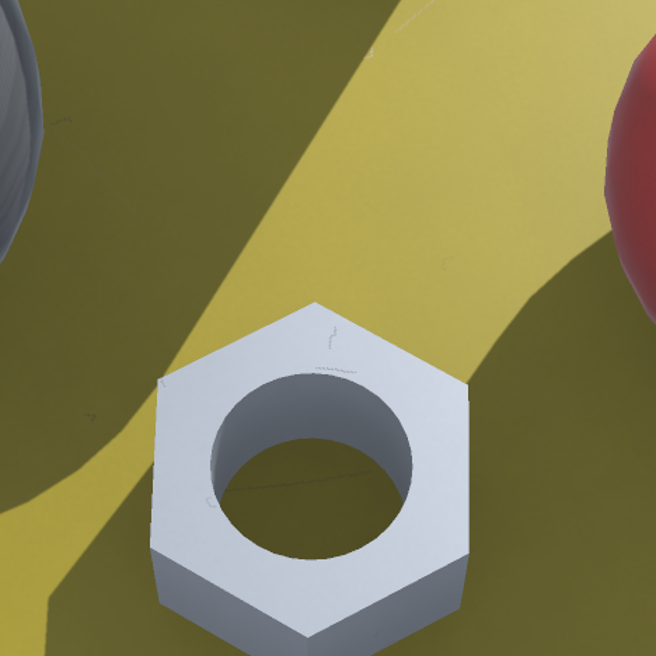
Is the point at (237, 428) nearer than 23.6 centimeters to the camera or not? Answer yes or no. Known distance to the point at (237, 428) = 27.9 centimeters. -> No
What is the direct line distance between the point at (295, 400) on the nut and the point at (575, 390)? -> 3.6 centimeters
